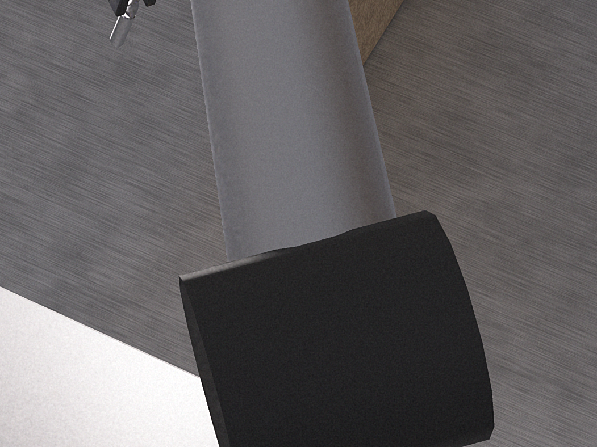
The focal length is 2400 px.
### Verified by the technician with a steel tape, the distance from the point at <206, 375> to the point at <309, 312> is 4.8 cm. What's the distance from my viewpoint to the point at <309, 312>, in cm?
77.6 cm.

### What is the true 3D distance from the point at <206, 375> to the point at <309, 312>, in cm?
4.8 cm.

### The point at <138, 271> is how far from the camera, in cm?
260.7 cm.

